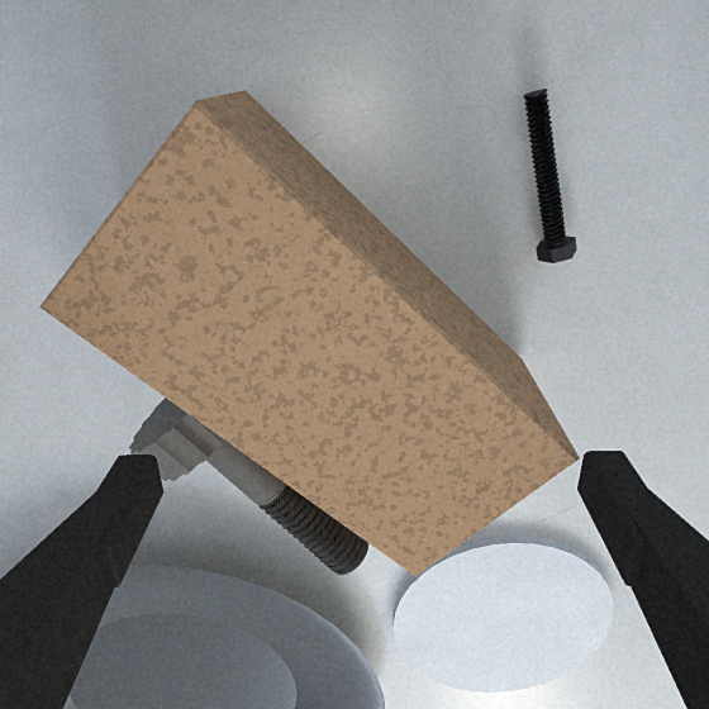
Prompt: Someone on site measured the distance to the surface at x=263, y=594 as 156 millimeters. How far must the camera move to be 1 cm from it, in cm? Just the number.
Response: 14.6

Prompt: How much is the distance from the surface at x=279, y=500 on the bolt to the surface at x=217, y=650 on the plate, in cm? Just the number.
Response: 8.1

